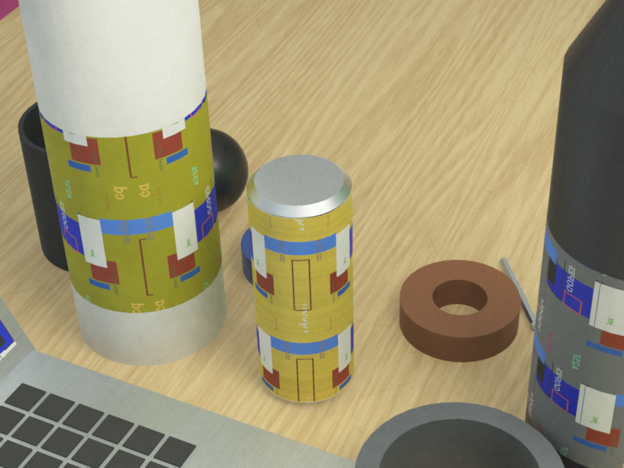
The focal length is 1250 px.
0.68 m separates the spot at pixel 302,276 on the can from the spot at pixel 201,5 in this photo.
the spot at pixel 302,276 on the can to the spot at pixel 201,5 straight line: 0.68 m
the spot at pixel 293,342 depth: 0.883 m
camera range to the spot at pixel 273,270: 0.849 m
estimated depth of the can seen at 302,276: 0.846 m
